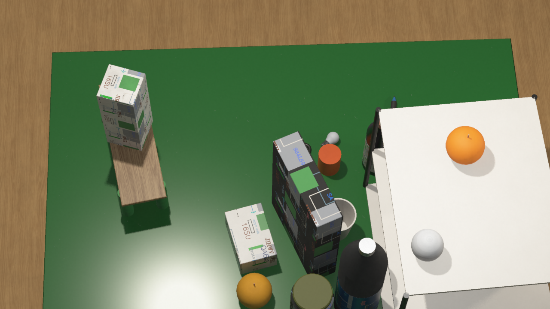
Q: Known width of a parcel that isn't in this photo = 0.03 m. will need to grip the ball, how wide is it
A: 0.06 m.
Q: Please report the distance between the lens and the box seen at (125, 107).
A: 2.47 m.
